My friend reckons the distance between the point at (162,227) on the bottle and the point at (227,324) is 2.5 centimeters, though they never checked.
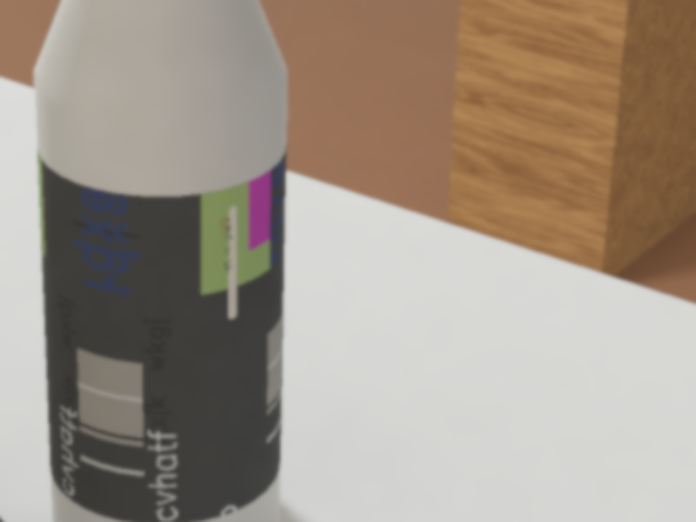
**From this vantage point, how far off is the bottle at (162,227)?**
~42.1 centimeters

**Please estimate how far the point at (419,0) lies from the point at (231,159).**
~235.2 centimeters

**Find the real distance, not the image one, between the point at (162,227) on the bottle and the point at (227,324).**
~2.7 centimeters

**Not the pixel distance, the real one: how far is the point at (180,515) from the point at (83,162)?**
~8.1 centimeters

